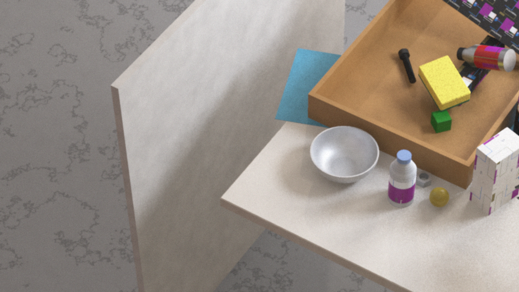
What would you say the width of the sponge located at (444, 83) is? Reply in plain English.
The width across the sponge located at (444, 83) works out to 0.08 meters.
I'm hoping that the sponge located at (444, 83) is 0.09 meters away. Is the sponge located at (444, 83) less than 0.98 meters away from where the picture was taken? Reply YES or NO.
NO.
